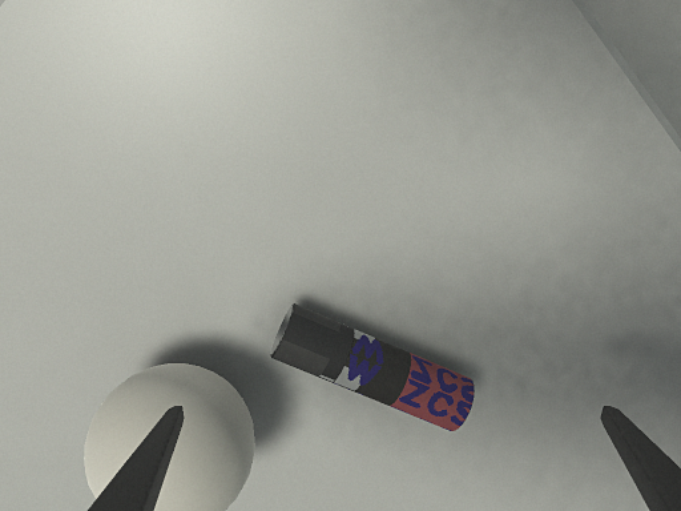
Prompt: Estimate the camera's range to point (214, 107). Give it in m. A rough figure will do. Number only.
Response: 0.13

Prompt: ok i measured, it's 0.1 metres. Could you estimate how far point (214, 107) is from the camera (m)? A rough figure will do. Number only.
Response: 0.1

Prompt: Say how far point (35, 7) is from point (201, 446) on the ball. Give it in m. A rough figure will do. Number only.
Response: 0.08

